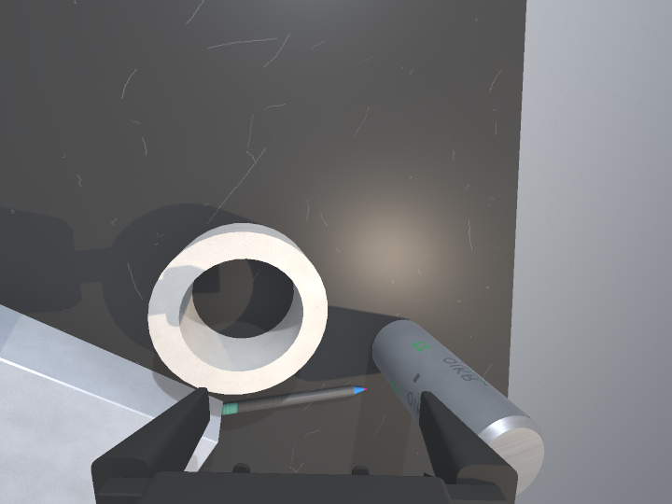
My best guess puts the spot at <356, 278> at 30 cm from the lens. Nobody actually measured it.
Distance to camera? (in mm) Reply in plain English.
The depth of the spot at <356, 278> is 270 mm.
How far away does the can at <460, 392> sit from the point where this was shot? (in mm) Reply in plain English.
The z-distance from the camera to the can at <460, 392> is 188 mm.
